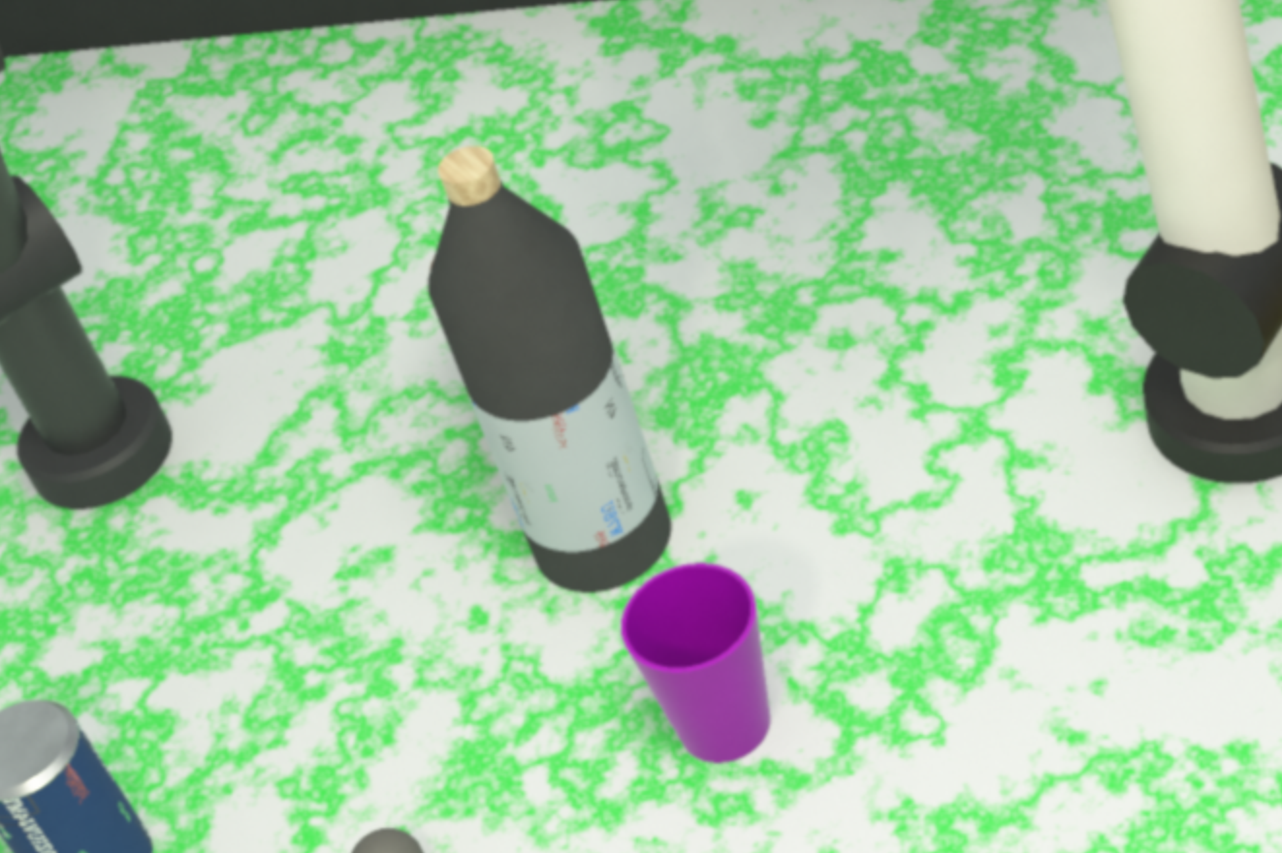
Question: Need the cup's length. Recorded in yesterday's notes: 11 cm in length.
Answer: 11 cm

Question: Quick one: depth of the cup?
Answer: about 141 cm

